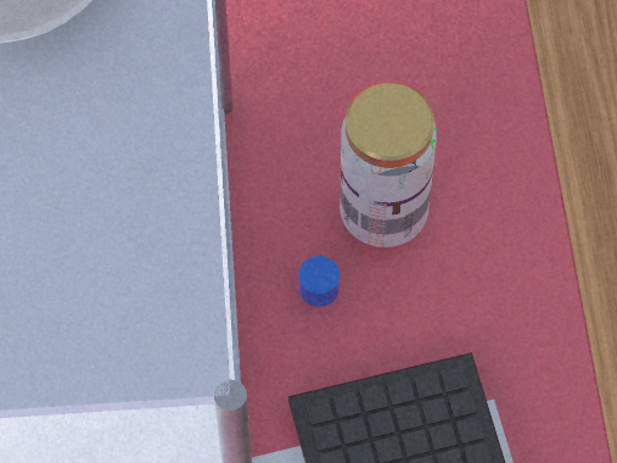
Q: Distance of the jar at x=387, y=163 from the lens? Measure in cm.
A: Around 150.4 centimetres.
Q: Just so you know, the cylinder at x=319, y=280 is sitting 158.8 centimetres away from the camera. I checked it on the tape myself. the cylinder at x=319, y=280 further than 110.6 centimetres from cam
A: Yes.
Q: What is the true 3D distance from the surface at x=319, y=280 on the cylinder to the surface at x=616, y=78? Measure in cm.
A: Around 102.8 centimetres.
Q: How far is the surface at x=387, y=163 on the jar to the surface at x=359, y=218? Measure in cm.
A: Around 9.3 centimetres.
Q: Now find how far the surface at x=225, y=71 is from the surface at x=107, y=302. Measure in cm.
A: Around 67.1 centimetres.
